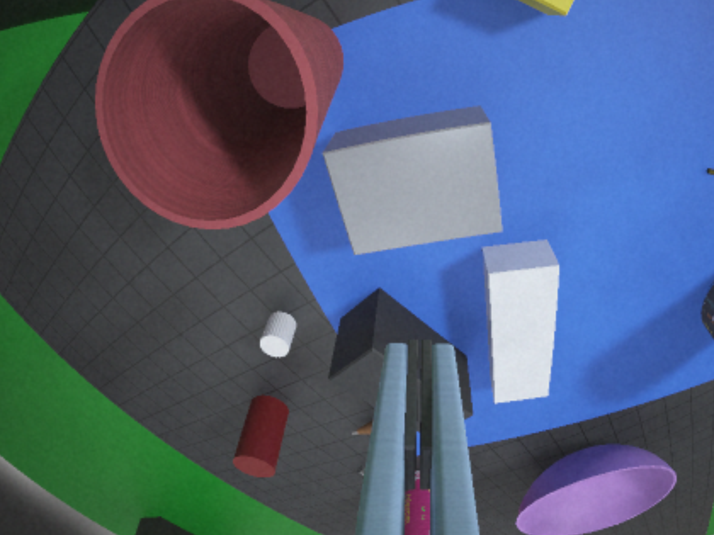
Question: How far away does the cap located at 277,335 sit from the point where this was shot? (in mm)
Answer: Approx. 263 millimetres.

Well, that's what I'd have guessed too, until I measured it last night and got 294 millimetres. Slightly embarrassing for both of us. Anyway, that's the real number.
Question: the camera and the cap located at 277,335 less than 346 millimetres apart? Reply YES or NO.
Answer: YES.

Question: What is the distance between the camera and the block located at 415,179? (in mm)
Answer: Approx. 201 millimetres.

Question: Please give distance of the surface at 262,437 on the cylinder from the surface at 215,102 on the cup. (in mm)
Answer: Approx. 274 millimetres.

